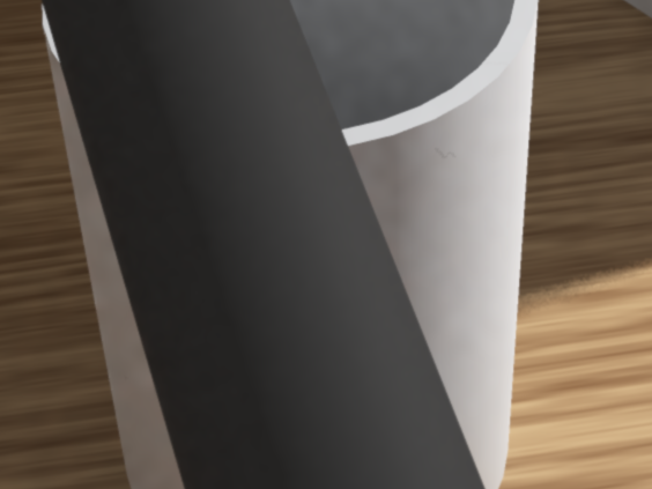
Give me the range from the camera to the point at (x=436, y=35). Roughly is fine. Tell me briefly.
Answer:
I'd say 0.26 metres.
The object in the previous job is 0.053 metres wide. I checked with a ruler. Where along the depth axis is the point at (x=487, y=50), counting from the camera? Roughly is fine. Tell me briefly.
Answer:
0.25 metres.
